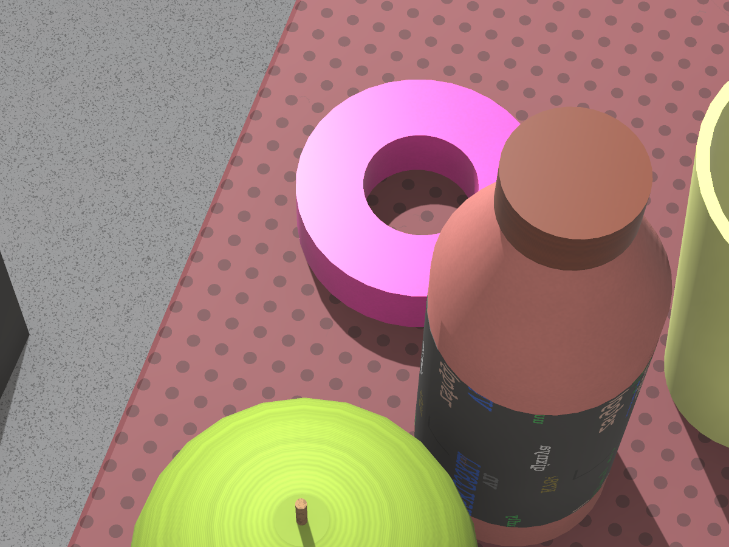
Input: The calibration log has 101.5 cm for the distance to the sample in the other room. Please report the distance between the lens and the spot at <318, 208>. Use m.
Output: About 0.494 meters
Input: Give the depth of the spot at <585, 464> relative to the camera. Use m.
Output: About 0.426 meters
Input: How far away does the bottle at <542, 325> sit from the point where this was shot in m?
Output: About 0.369 meters
